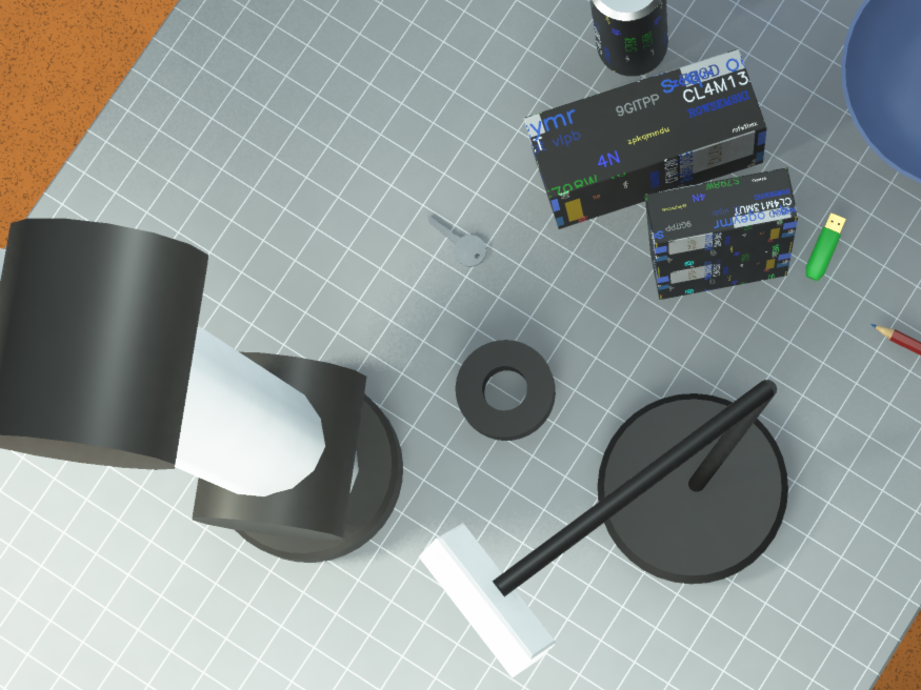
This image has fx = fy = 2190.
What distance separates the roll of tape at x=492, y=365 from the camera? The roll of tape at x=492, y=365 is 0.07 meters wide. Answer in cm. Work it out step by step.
Actual size ≈ 7.0 cm (as stated)
Endpoints: (456, 390), (555, 390)
Size in the image = 555 - 456 = 99 px
Distance from the camera = focal length * actual size / size in the image = 2190 * 7.0 / 99 = 154.8 cm
